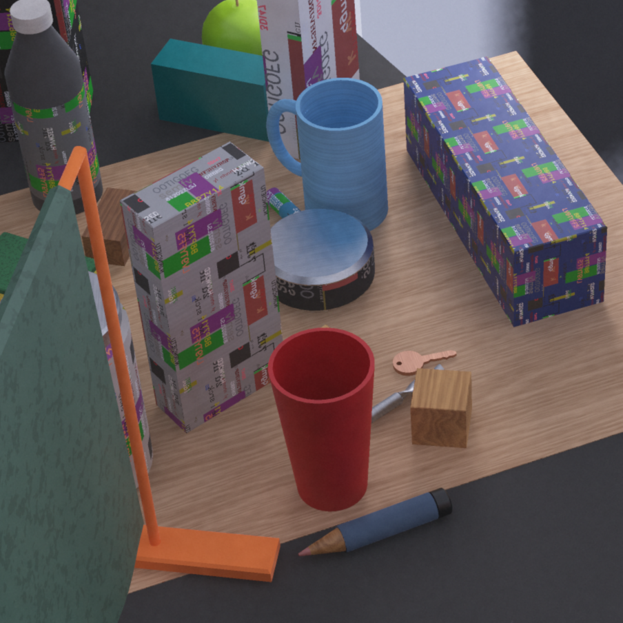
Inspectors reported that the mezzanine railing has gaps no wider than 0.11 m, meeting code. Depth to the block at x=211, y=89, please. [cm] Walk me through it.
Real span ≈ 6.8 cm
Edges: (205, 128), (220, 48)
Span in the image = √((220 − 205)² + (128 − 48)²) = 81 px
Focal length ≈ 1900 px
Depth = focal length × real span ÷ span in the image = 1900 × 6.8 ÷ 81 = 159.5 cm
